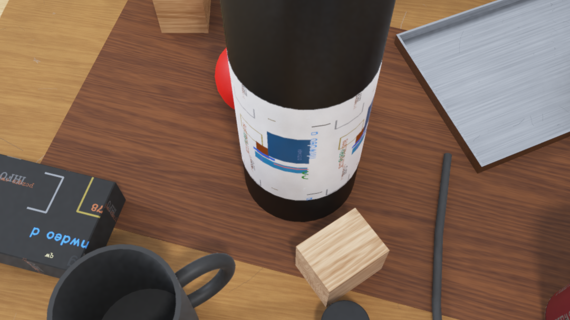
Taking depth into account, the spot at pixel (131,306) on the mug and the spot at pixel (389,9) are 27.2cm apart.
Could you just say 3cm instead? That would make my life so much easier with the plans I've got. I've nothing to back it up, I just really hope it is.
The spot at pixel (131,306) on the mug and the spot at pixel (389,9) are 27.2cm apart.
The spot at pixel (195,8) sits 51cm from the camera.
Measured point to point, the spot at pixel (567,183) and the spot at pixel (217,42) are 31.7cm apart.
